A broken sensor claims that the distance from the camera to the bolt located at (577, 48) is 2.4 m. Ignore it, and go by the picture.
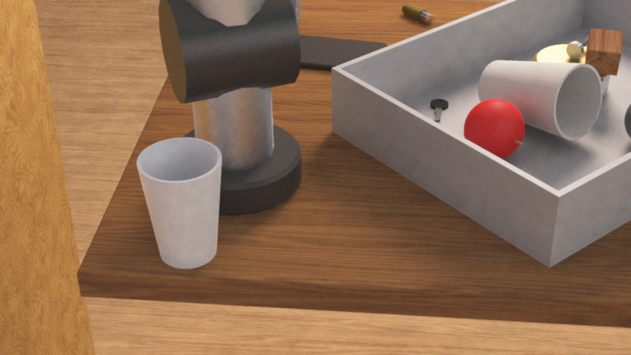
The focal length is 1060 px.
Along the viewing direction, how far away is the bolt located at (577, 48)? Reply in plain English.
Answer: The distance between the lens and the bolt located at (577, 48) is 1.162 m.
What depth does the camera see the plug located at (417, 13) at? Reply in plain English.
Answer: In camera coordinates, the plug located at (417, 13) has a depth of 1.338 m.
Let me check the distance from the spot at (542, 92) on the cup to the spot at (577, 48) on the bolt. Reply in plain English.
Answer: Measured point to point, the spot at (542, 92) on the cup and the spot at (577, 48) on the bolt are 0.141 m apart.
